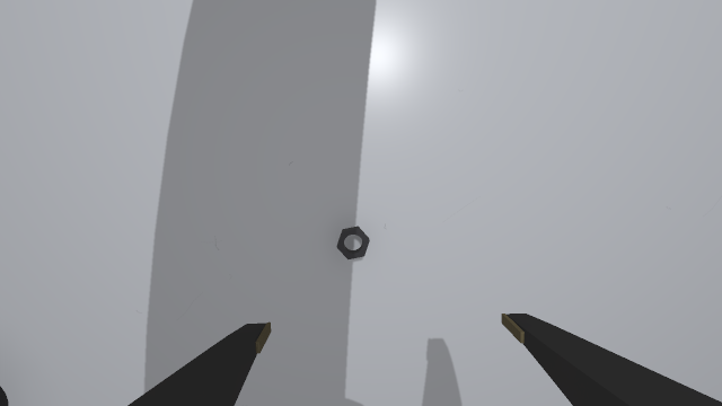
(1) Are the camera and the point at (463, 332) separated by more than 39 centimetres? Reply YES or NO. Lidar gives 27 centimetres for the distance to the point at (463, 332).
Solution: NO
